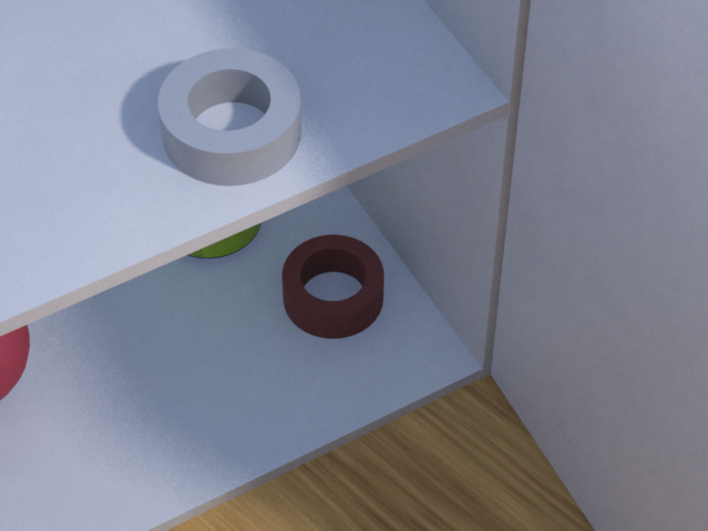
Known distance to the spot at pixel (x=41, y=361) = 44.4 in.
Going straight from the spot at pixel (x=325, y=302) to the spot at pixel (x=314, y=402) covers 2.4 in.
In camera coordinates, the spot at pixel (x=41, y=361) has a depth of 44.4 in.
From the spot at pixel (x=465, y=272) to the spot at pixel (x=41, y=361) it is 10.5 in.
